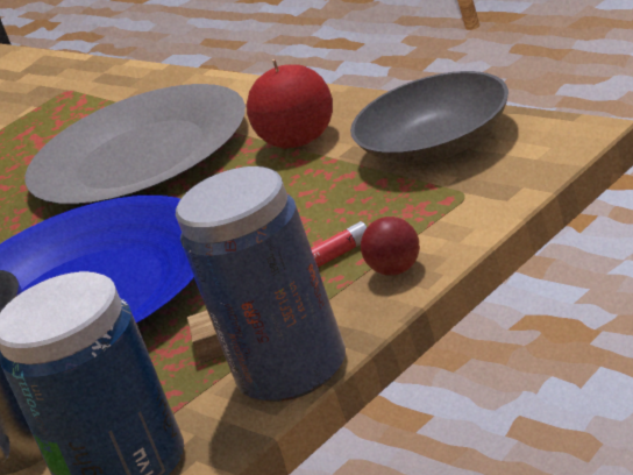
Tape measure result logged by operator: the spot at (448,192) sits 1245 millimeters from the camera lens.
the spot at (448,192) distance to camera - 1245 millimeters
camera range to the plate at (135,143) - 1478 millimeters
